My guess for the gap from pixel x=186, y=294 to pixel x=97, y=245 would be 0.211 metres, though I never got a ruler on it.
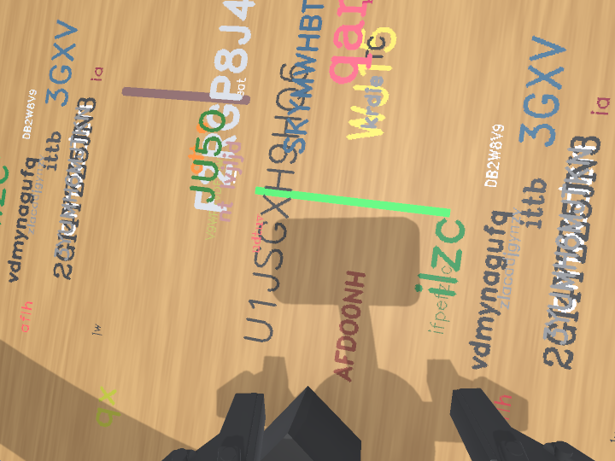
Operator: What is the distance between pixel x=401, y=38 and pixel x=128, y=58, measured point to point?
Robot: 0.161 metres
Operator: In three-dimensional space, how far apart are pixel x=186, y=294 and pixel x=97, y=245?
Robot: 0.065 metres
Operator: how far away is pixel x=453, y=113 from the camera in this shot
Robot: 0.184 metres
